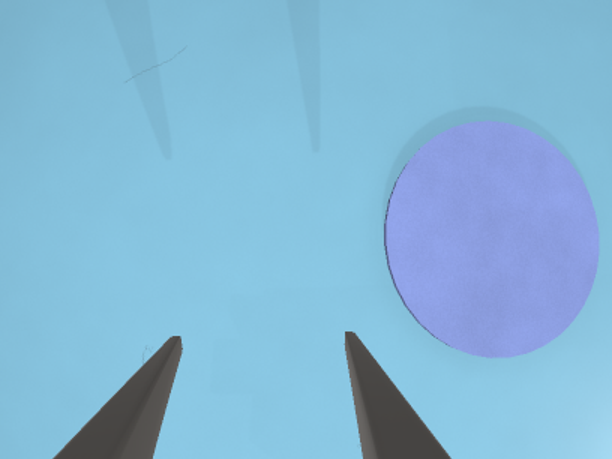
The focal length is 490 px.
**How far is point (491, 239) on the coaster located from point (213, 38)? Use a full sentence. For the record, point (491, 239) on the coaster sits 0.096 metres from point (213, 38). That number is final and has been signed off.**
The segment joining point (491, 239) on the coaster and point (213, 38) has a length of 0.096 metres.

